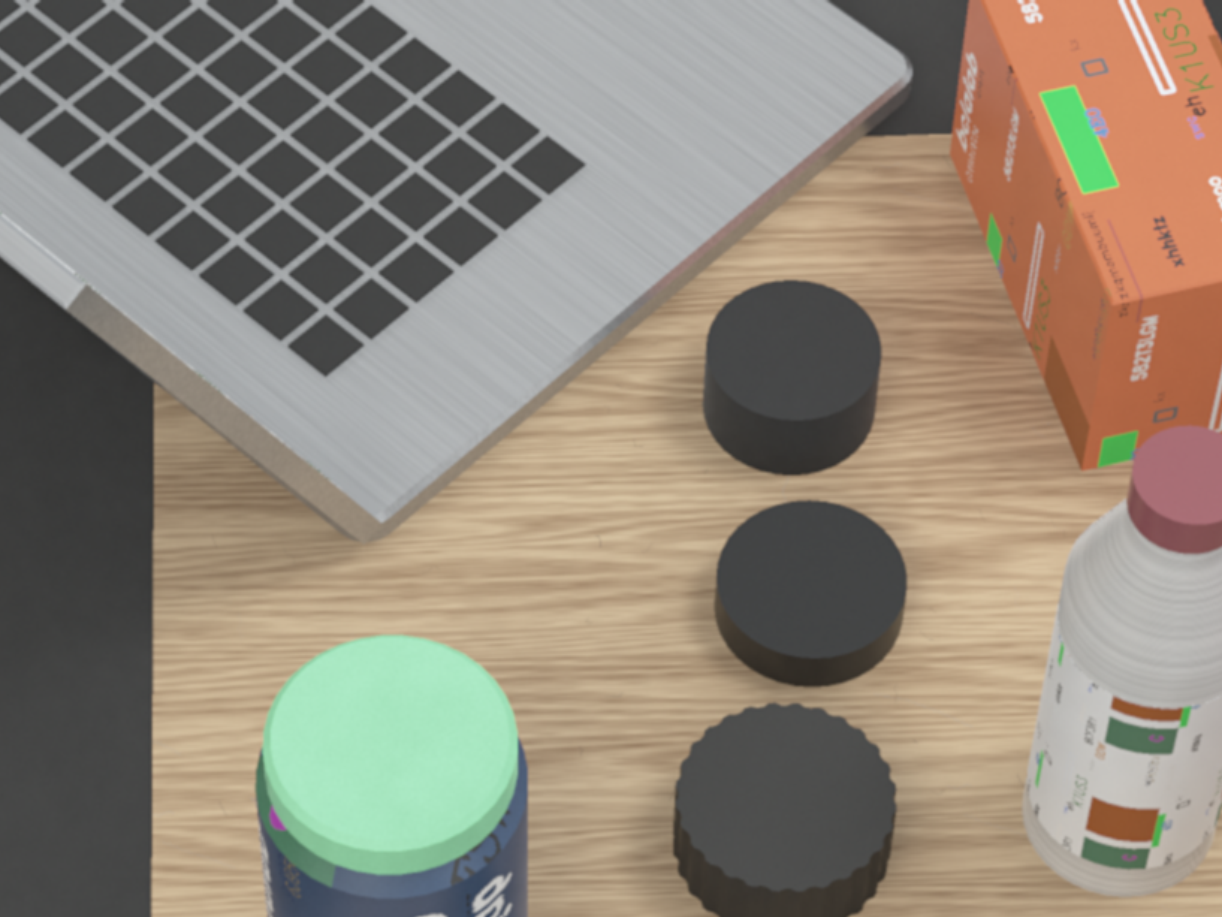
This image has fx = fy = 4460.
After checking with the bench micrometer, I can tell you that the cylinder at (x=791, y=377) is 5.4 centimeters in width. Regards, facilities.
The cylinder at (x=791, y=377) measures 5.4 centimeters across.
